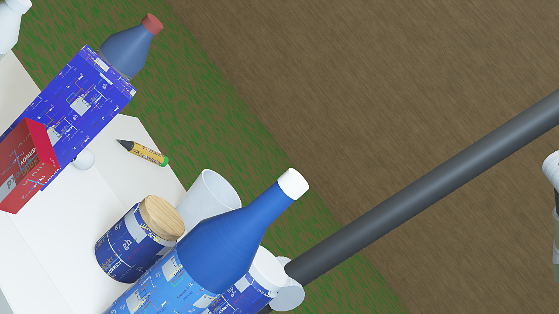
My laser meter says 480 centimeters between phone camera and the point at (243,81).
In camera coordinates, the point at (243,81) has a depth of 480 centimeters.
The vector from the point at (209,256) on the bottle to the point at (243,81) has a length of 384 centimeters.
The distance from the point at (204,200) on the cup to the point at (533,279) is 312 centimeters.
